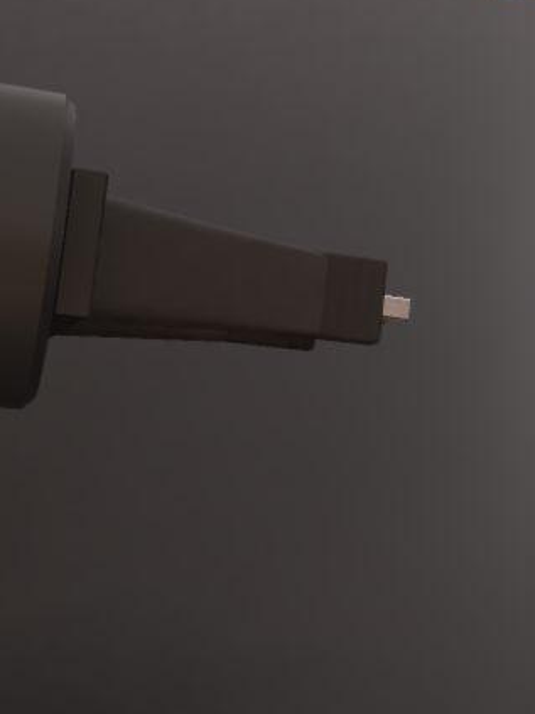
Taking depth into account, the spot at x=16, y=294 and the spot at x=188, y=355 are 23.8 cm apart.
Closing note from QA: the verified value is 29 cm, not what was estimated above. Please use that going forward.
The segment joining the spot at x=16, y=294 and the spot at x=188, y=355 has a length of 29 cm.
